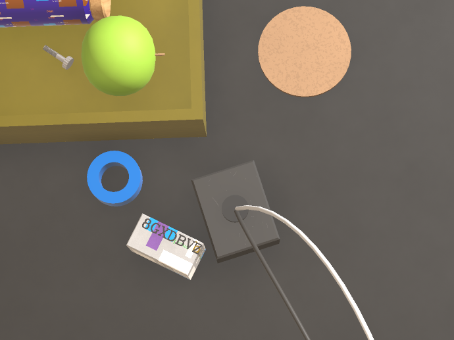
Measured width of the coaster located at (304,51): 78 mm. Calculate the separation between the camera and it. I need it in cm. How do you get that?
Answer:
True size ≈ 7.8 cm (your figure)
Edges: (258, 51), (351, 51)
Size in pixels = 351 - 258 = 93 px
Focal length ≈ 1030 px
Depth = focal length · true size / size in pixels = 1030 · 7.8 / 93 = 86.4 cm
